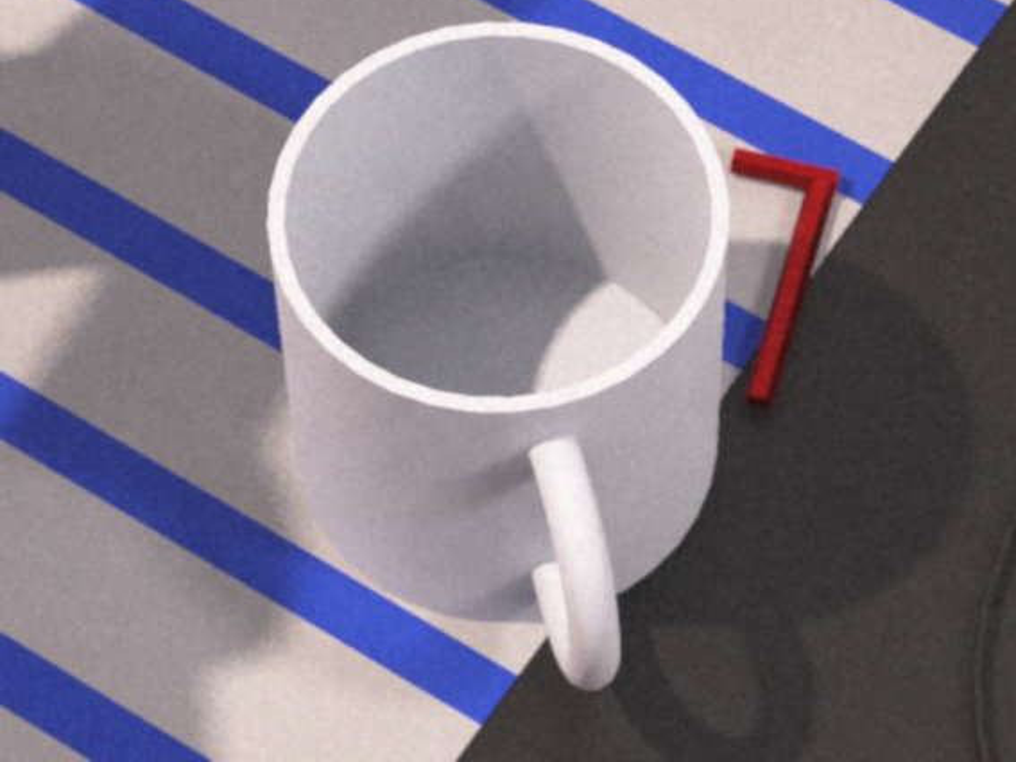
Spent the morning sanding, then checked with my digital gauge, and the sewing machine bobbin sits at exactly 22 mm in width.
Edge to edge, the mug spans 87 mm.
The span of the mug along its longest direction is 123 mm.
